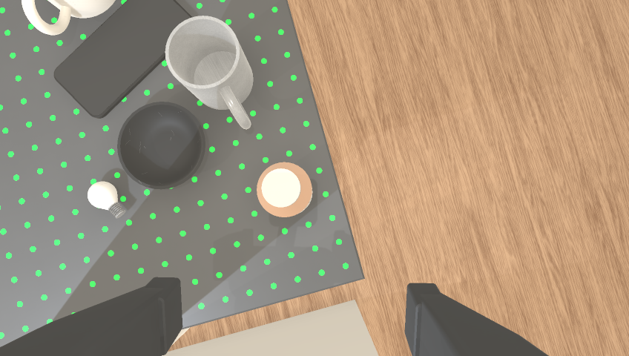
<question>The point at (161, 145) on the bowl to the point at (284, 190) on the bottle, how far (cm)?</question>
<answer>18.7 centimeters</answer>
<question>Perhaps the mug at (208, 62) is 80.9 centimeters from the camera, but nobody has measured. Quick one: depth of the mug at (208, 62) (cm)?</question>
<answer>46.3 centimeters</answer>
